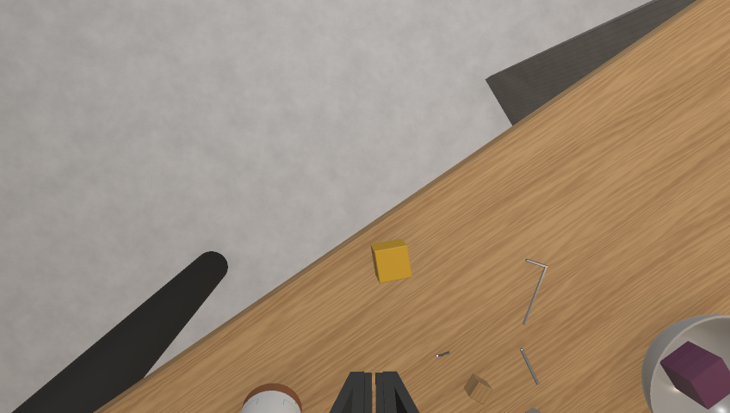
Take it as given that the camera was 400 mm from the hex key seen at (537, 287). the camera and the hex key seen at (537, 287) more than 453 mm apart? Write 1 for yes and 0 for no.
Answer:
0
